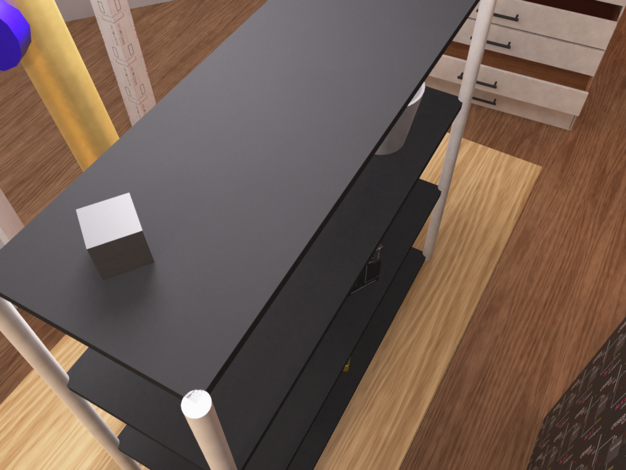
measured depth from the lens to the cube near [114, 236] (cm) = 36
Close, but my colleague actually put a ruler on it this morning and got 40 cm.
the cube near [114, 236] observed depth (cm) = 40
